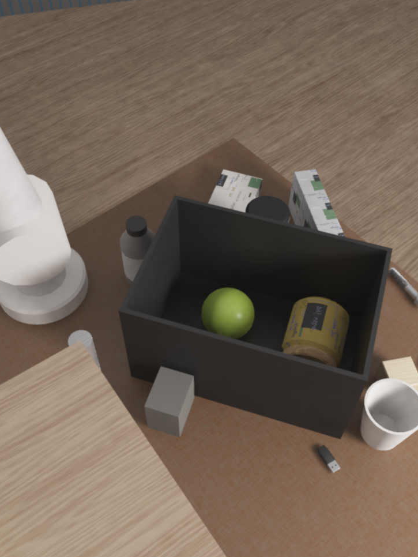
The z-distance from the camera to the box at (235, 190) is 107.2 centimeters.
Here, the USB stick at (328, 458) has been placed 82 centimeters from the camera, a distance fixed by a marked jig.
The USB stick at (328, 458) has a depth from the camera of 82 centimeters.
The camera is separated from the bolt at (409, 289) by 97.2 centimeters.
